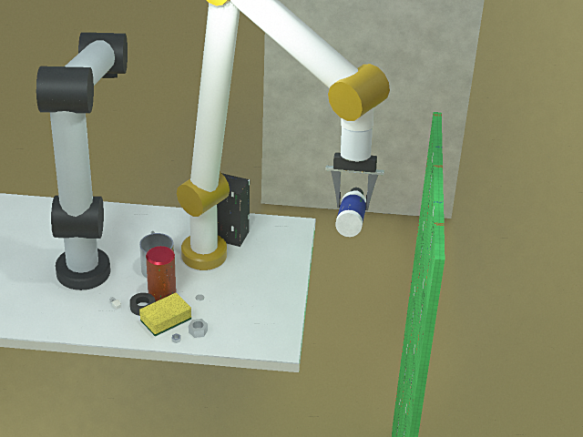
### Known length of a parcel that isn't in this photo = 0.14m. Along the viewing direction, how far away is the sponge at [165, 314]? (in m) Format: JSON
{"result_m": 2.68}

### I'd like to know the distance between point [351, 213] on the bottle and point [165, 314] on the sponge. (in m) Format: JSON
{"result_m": 0.56}

